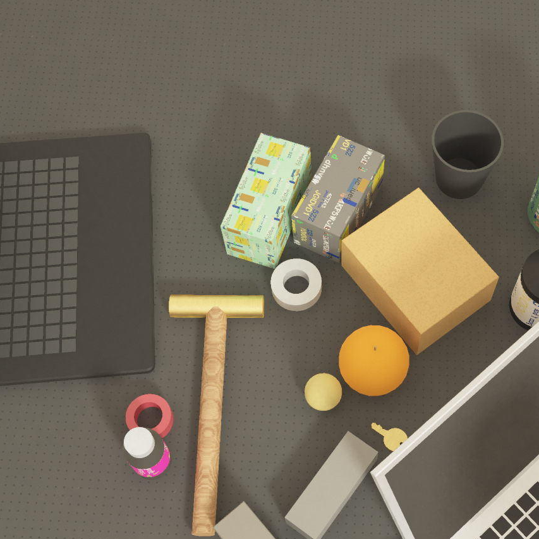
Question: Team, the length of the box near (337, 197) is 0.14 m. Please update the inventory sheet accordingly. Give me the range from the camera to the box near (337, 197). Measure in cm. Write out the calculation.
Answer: Real span: about 14.0 cm (your figure)
Edge pixels: (309, 249), (365, 147)
Apparent span = sqrt((365 - 309)^2 + (249 - 147)^2) = 116 px
Focal length: about 1000 px
Depth = focal length * real span / apparent span = 1000 * 14.0 / 116 = 120.7 cm
